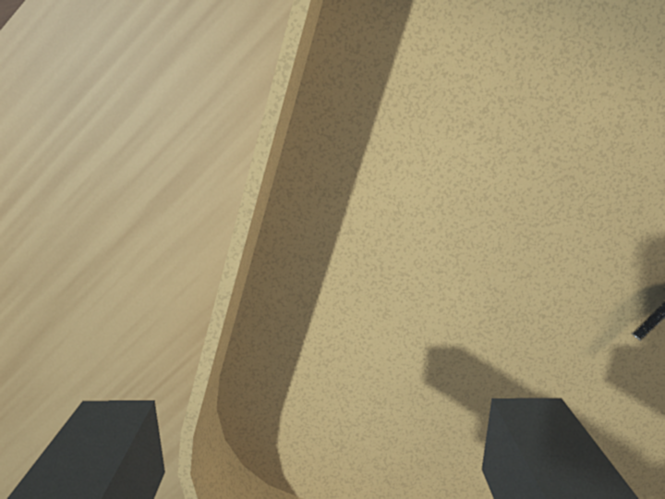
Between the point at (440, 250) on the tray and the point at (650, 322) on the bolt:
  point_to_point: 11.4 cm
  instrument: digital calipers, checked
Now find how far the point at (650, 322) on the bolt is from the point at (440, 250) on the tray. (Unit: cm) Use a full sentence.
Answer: Measured in 3D, the distance from the point at (440, 250) on the tray to the point at (650, 322) on the bolt is 11.4 centimeters.
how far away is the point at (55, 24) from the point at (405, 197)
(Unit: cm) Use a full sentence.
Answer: The Euclidean distance from the point at (405, 197) to the point at (55, 24) measures 18 centimeters.
